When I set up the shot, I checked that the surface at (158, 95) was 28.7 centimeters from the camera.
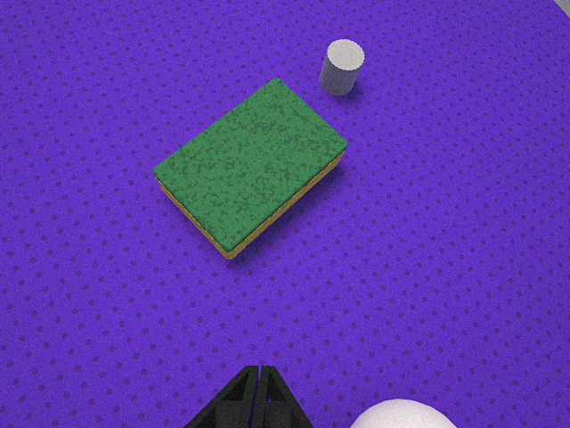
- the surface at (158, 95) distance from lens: 28.7 centimeters
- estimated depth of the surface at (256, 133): 25.3 centimeters
